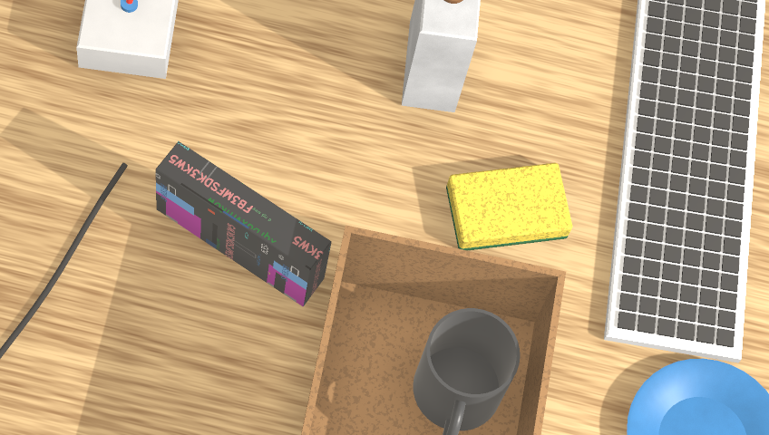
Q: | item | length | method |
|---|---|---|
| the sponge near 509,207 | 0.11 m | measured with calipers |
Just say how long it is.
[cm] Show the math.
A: Actual size ≈ 11.0 cm (your figure)
There's nothing to calculate: the length is 11.0 cm.
